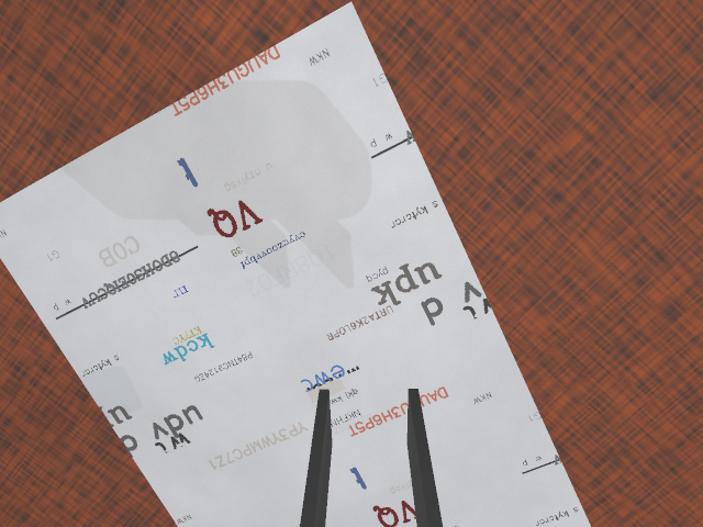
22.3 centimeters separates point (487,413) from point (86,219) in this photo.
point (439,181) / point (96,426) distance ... 22.4 centimeters
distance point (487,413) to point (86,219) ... 22.3 centimeters
